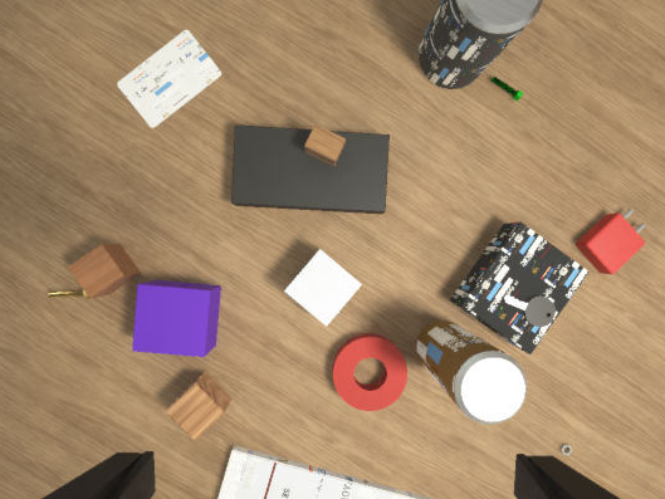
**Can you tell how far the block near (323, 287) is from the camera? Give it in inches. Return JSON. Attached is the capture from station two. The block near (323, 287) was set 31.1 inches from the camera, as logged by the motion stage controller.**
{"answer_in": 31.1}

